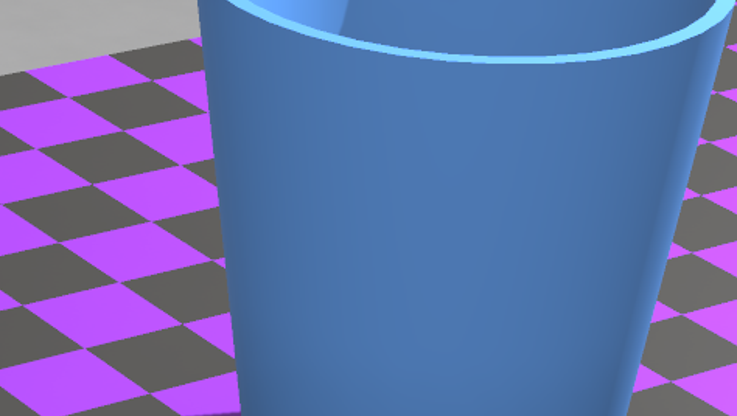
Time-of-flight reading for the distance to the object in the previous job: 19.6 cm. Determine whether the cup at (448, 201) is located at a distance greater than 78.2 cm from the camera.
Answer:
No
